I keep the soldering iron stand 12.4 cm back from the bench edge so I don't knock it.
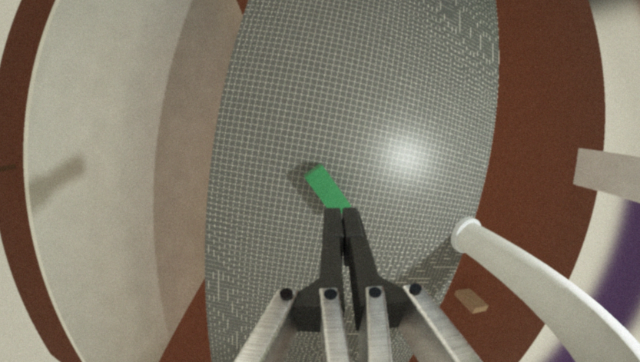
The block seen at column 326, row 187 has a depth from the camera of 41.1 cm.
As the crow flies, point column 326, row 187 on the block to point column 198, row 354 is 224.1 cm.
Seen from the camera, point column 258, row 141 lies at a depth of 42.2 cm.
